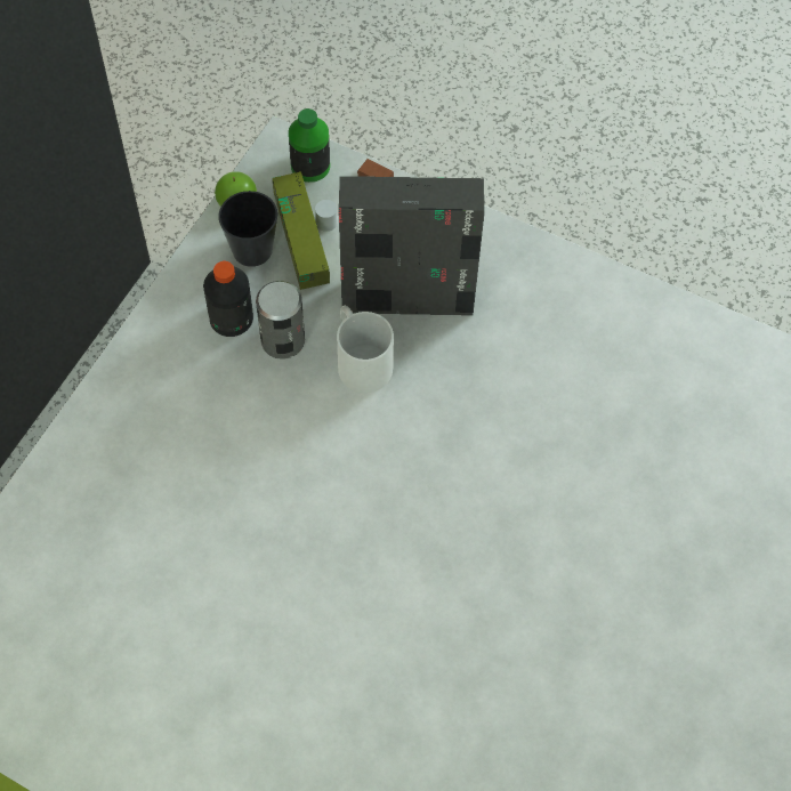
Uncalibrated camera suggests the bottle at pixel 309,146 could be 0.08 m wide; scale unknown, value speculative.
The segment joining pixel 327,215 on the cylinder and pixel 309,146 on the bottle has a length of 0.11 m.
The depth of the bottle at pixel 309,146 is 2.25 m.
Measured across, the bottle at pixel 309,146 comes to 0.06 m.
